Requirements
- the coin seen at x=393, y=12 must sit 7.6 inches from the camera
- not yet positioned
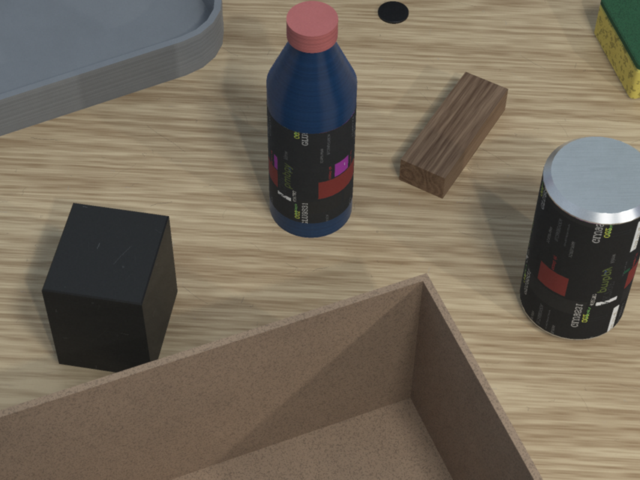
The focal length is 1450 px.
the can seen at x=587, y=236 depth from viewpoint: 32.2 inches
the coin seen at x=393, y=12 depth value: 42.6 inches
